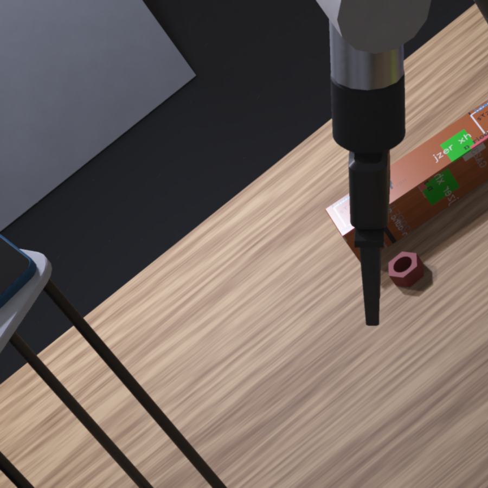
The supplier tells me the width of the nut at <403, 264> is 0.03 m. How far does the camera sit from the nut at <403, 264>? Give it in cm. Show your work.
True size = 3.0 cm (given)
Edges: (392, 280), (419, 258)
Size in pixels = sqrt((419 - 392)^2 + (280 - 258)^2) = 35 px
Focal length: about 2360 px
Distance from the camera = focal length * true size / size in pixels = 2360 * 3.0 / 35 = 202.3 cm
